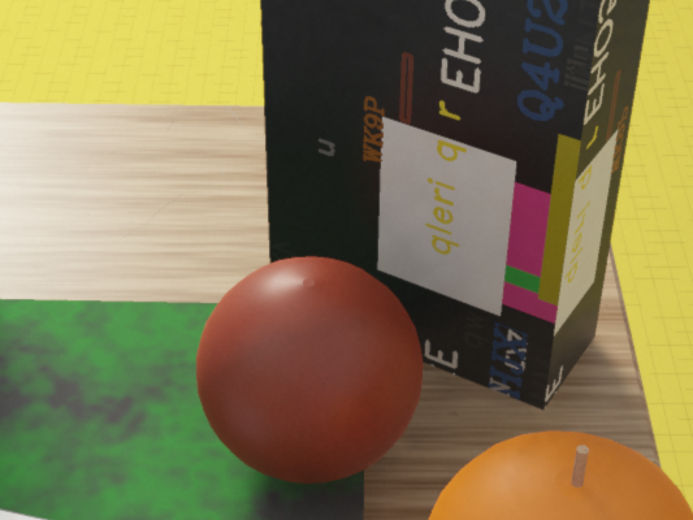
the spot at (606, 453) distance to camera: 30.3 cm
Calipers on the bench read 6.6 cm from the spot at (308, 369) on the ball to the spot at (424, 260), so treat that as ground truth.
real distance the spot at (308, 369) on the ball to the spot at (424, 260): 6.6 cm
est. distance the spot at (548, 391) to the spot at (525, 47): 10.5 cm
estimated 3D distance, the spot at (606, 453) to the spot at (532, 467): 1.7 cm
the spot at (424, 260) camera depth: 38.3 cm
